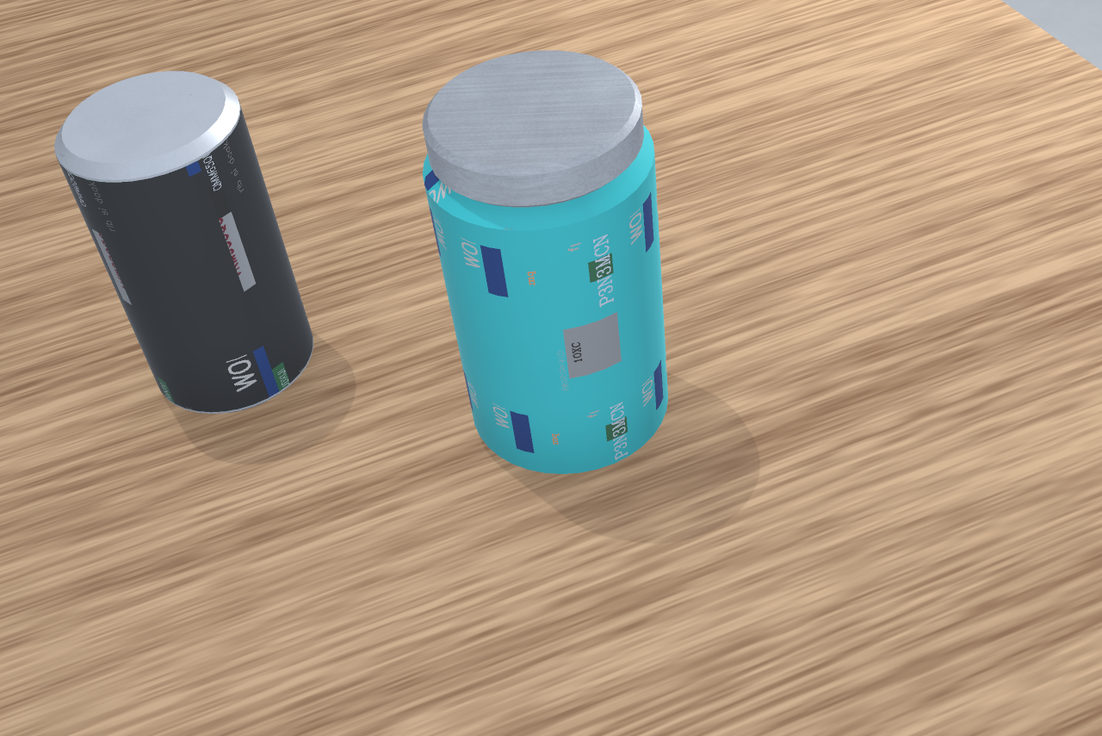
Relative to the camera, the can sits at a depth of 18 inches.
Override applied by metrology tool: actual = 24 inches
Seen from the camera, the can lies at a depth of 24 inches.
